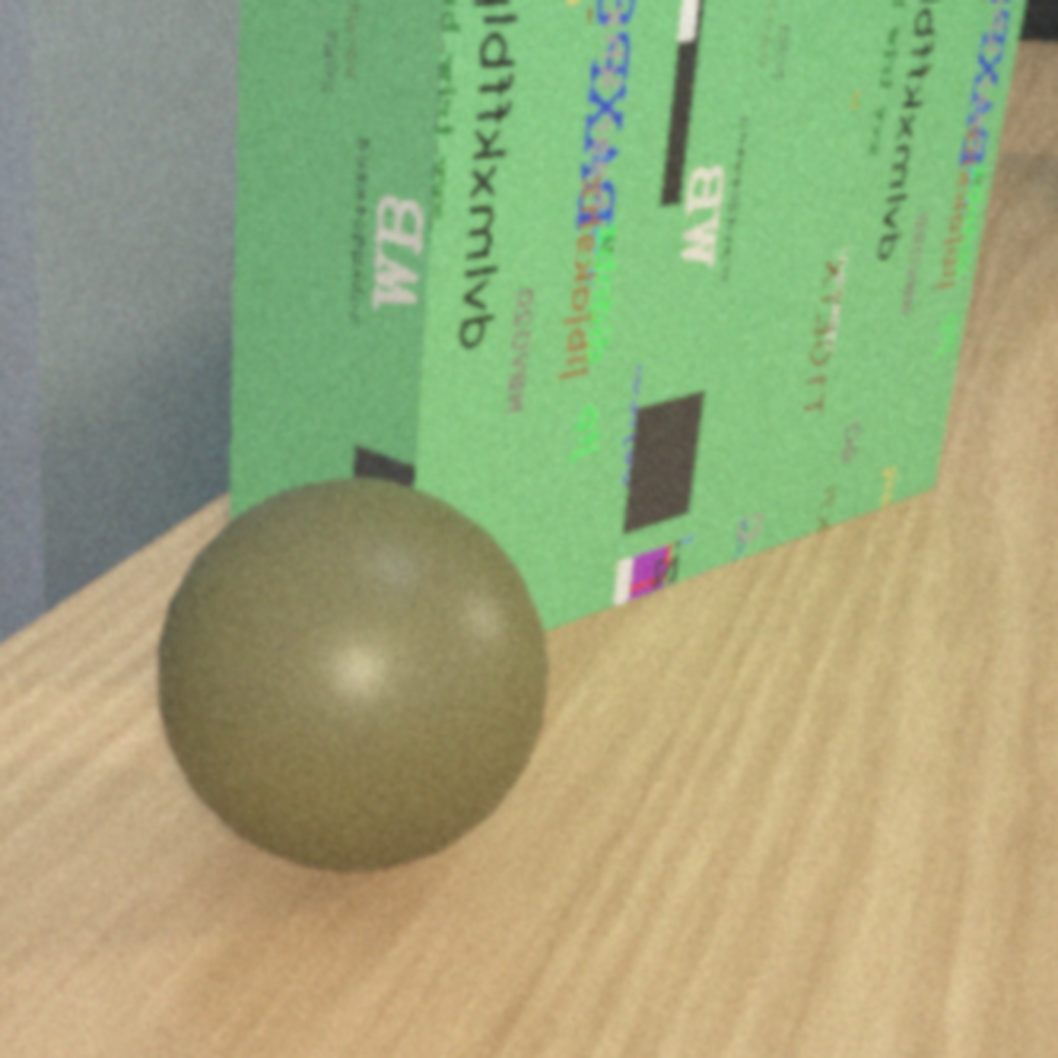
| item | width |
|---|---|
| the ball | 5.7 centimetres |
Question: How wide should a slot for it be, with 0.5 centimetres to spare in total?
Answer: 6.2 centimetres.

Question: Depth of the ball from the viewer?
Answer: About 24.8 centimetres.

